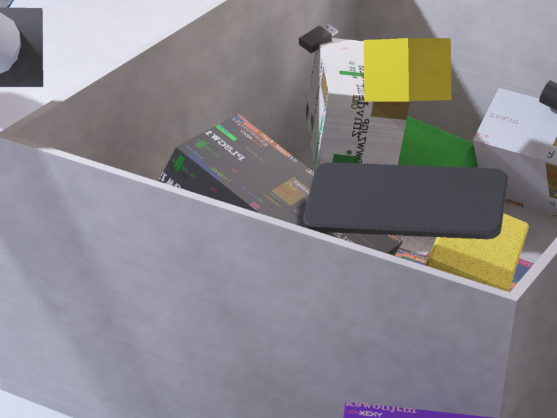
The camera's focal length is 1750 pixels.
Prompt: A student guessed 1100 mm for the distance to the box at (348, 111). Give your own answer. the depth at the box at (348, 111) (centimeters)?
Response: 149.5

